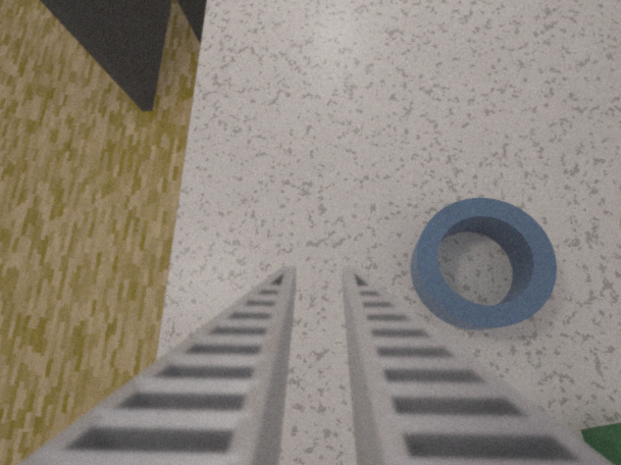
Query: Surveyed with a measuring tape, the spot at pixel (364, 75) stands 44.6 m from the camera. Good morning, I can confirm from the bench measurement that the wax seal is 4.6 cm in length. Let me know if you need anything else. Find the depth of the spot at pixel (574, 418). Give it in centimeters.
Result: 32.5 cm.
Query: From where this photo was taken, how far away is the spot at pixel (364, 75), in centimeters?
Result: About 44.6 cm, going by the photo. Is 44.6 m a typo?
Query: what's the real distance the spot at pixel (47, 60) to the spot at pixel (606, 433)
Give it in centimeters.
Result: 218.7 cm.
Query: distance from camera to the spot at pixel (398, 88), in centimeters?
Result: 43.6 cm.
